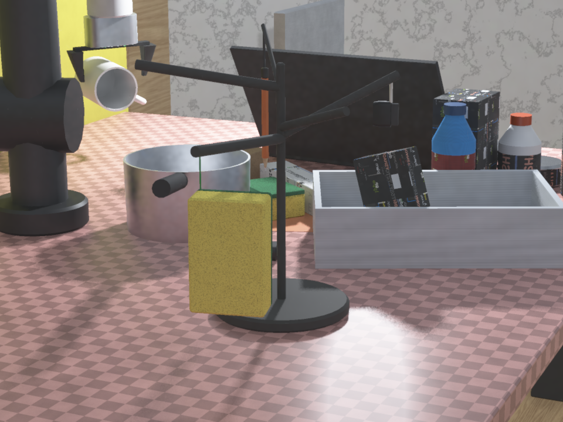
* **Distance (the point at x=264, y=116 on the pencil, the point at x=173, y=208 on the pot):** 0.21 metres
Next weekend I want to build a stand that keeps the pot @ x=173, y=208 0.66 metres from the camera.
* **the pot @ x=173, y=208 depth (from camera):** 1.68 metres
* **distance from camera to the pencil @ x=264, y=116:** 1.54 metres
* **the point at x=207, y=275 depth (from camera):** 1.24 metres
